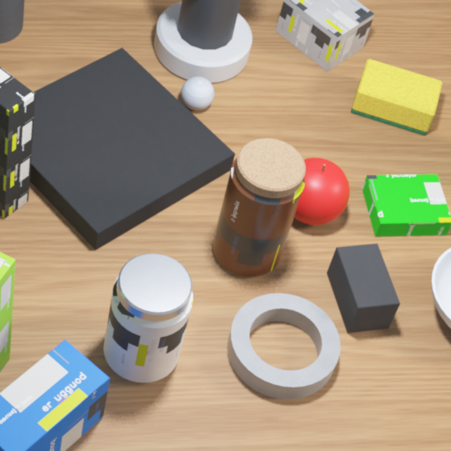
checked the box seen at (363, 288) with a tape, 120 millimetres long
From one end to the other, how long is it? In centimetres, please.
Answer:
It's 12cm long.
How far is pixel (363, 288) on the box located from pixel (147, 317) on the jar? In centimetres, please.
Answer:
I get 34cm.
